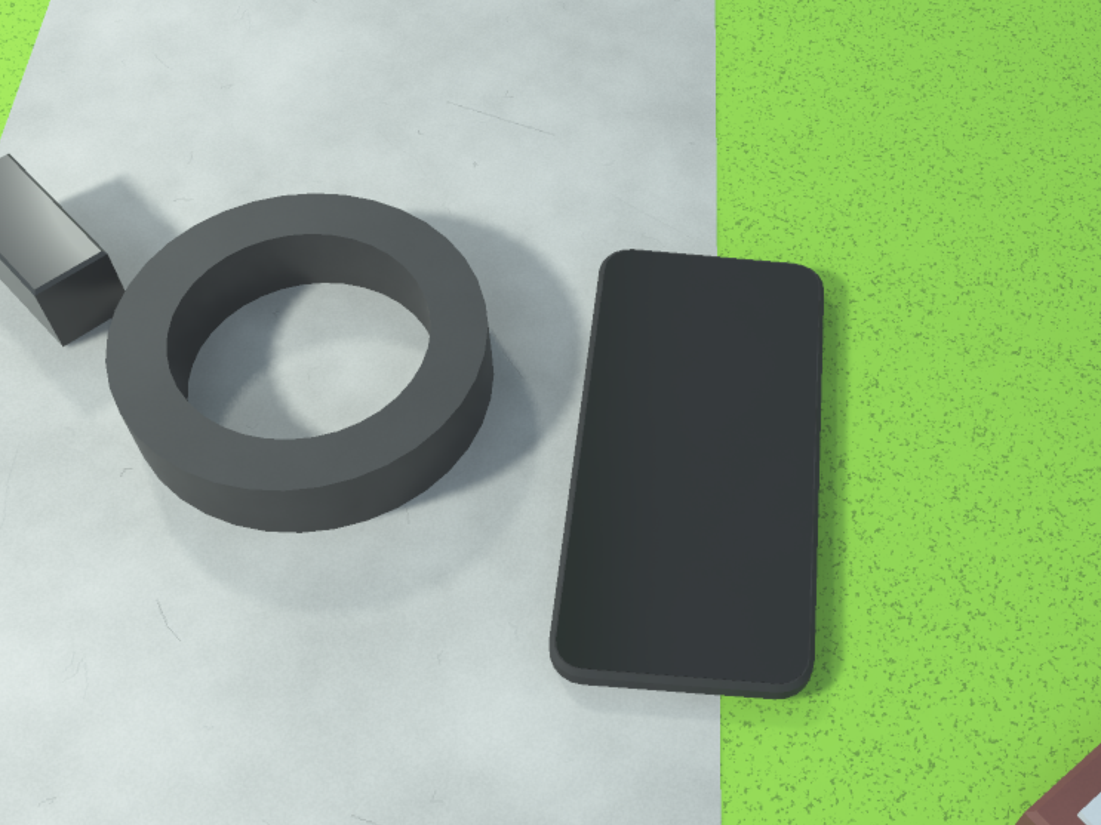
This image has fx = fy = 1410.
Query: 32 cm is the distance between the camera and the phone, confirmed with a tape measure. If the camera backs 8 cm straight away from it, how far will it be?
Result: It works out to 40 cm.
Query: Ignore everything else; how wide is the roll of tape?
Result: 8 cm wide.
